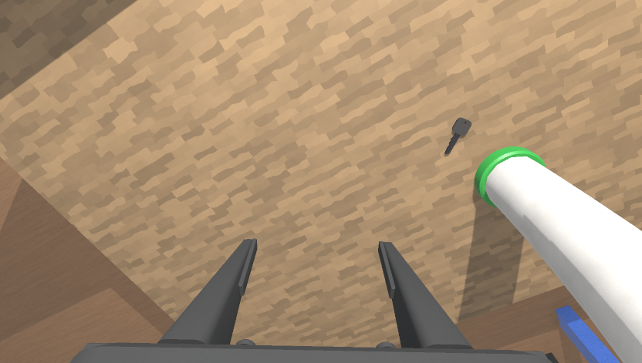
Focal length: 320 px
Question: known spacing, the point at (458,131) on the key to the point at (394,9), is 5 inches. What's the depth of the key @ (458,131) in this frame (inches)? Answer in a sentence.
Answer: It's 12 inches away.

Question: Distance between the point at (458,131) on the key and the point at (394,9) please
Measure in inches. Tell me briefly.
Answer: Straight line: 5 inches.

